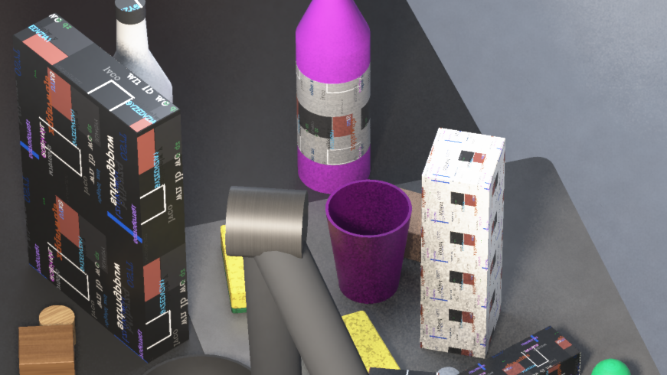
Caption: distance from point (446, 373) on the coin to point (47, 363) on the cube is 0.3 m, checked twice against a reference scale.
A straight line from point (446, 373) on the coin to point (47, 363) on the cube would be 0.3 m long.
